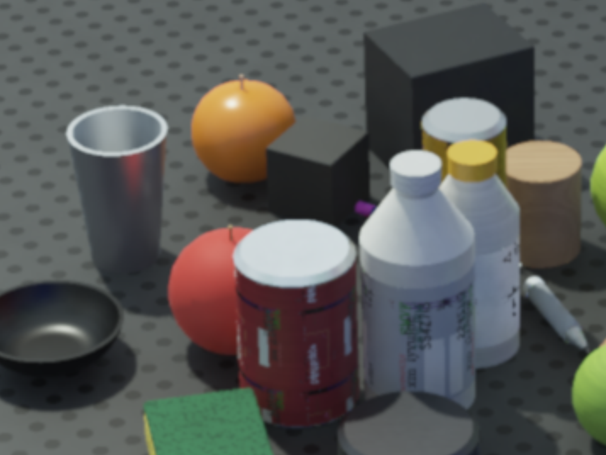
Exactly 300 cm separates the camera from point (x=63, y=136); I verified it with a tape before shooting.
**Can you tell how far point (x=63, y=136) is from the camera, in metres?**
3 m.

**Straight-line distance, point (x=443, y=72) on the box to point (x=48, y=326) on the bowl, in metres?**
About 0.41 m.

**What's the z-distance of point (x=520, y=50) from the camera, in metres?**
About 2.87 m.

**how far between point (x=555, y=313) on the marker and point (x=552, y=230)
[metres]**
About 0.1 m.

